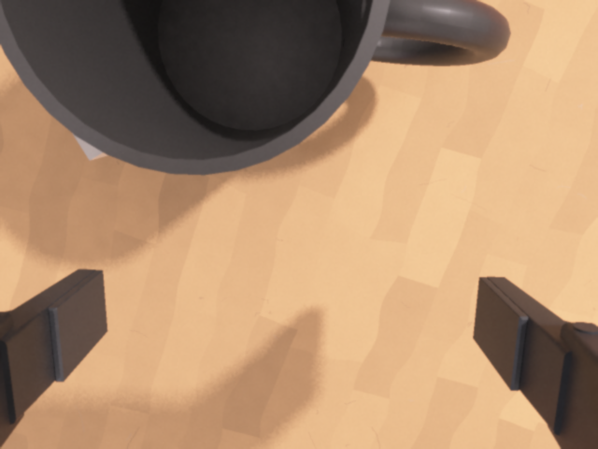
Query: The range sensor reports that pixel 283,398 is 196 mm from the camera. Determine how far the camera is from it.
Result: 196 mm.
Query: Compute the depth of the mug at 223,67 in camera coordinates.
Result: 164 mm.
